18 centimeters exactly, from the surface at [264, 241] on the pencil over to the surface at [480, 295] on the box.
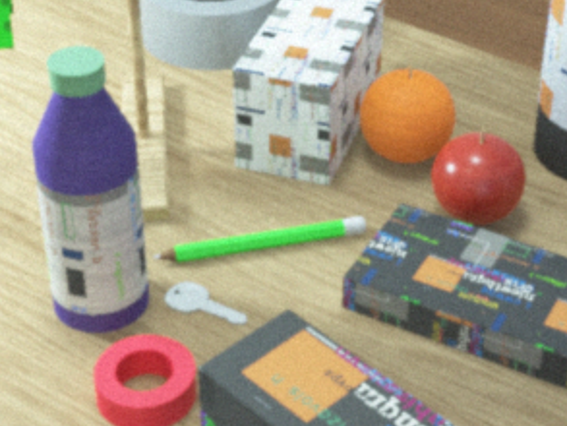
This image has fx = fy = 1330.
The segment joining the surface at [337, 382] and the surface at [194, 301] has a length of 21 centimeters.
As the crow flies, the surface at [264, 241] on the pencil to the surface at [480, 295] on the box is 18 centimeters.
